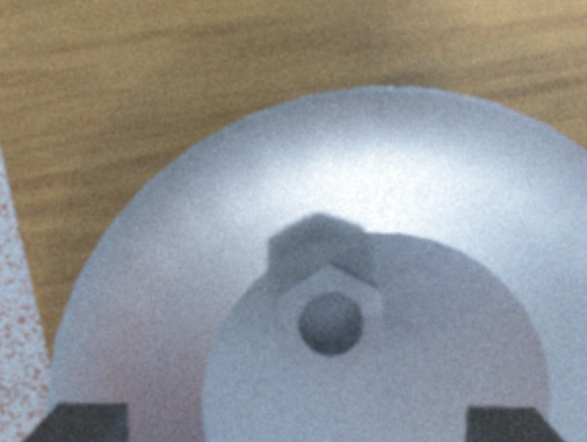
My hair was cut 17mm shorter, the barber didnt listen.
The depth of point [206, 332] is 230mm.
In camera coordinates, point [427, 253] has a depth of 229mm.
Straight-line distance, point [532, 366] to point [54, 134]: 176mm.
